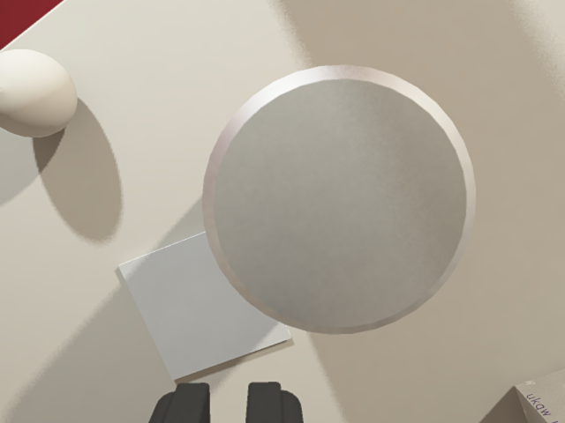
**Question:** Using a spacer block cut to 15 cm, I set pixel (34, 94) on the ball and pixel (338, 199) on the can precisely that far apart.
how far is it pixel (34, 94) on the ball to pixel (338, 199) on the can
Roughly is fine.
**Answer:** Straight line: 15 cm.

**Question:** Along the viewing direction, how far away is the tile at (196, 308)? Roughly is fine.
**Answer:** The camera is 23 cm from the tile at (196, 308).

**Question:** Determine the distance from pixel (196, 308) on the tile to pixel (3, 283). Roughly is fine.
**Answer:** Straight line: 11 cm.

